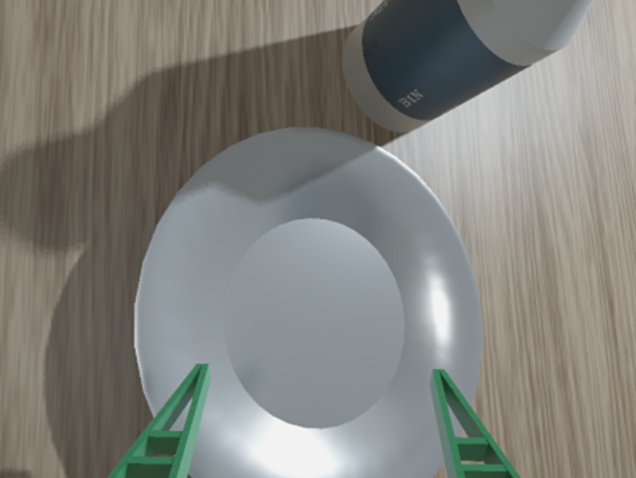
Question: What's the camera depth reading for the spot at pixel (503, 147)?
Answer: About 27.5 centimeters.

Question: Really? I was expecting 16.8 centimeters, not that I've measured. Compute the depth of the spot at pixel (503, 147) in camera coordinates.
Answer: I'd estimate 27.5 centimeters.

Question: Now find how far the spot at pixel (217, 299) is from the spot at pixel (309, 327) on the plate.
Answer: I'd say 3.8 centimeters.

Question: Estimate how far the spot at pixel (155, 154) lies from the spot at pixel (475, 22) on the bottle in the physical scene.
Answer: Around 11.6 centimeters, point to point.

